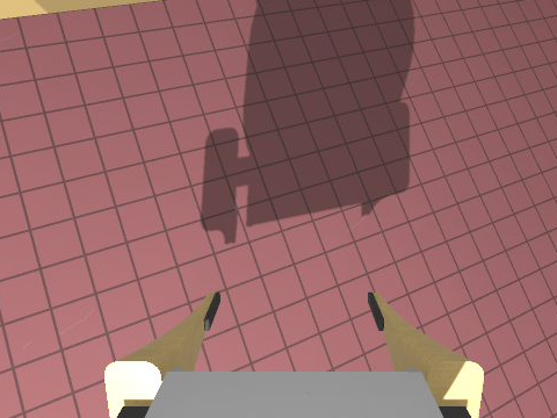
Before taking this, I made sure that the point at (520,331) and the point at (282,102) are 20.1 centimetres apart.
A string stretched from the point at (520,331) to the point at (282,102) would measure 20.1 centimetres.
